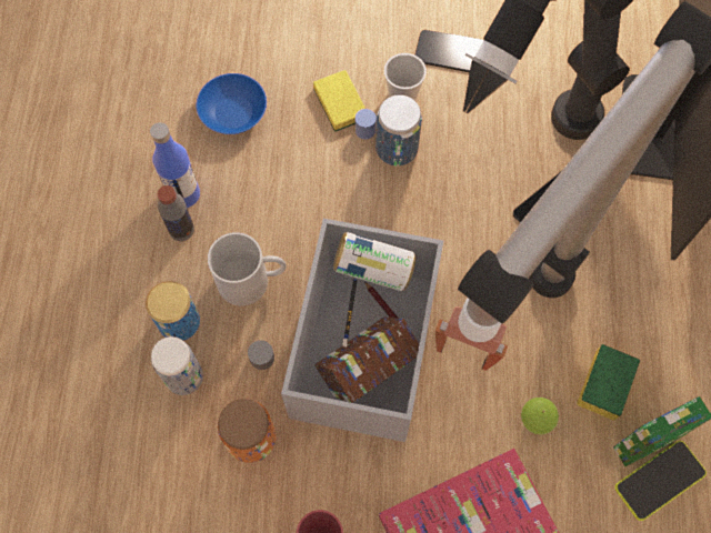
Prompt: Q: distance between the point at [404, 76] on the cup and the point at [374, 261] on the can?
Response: 19.1 inches or so.

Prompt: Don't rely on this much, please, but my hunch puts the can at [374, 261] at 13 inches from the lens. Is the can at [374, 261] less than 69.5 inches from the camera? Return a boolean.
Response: true

